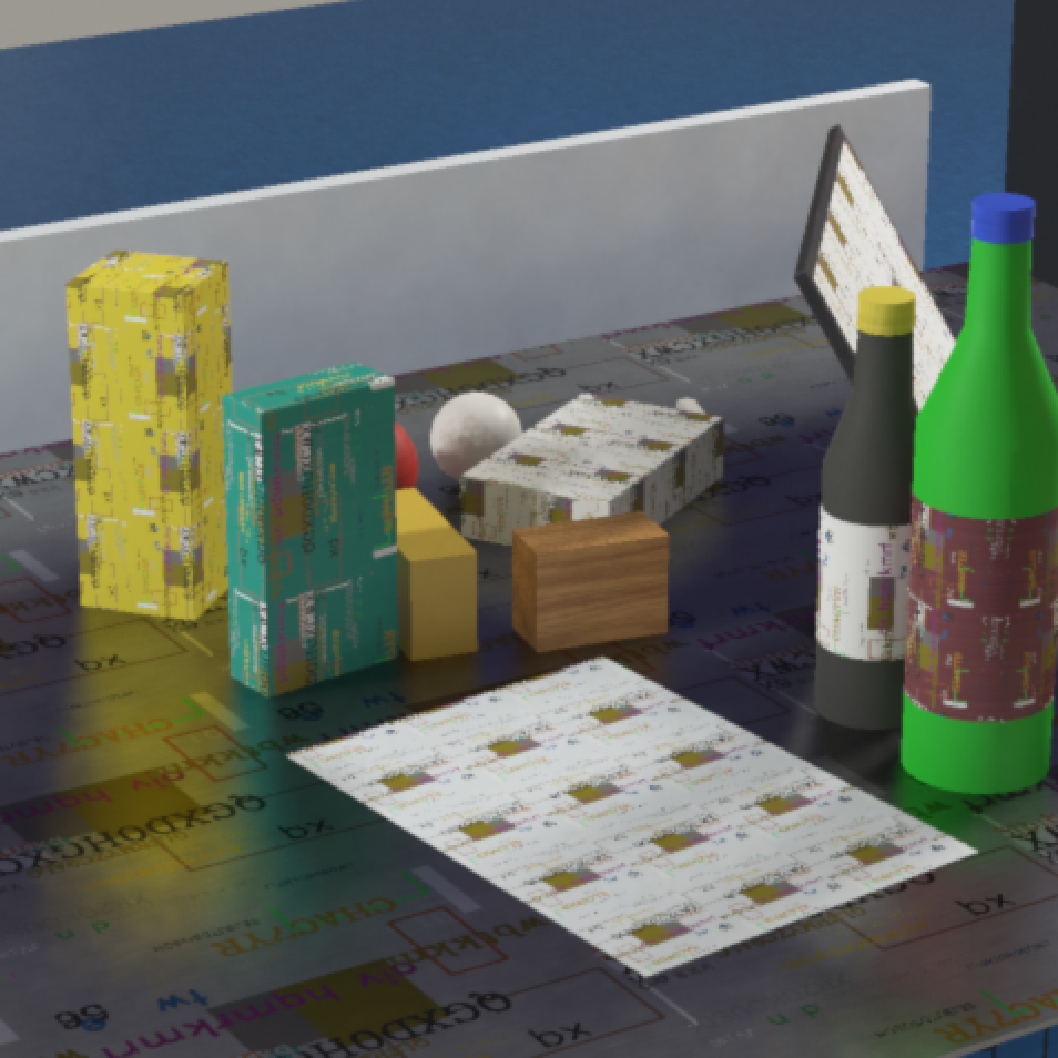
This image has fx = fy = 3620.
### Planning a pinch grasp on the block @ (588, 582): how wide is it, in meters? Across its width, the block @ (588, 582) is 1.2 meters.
Roughly 0.09 meters. The 1.2 meters figure must have the wrong number or unit.

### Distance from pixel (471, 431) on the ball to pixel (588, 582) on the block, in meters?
~0.24 meters.

